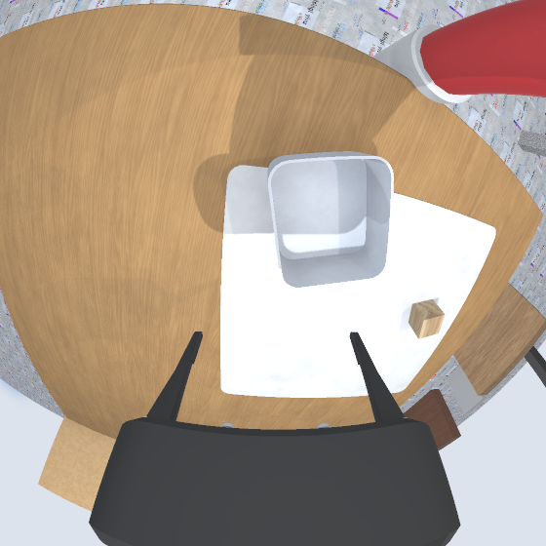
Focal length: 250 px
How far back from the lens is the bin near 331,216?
~242 mm
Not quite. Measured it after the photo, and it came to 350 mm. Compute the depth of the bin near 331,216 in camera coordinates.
350 mm
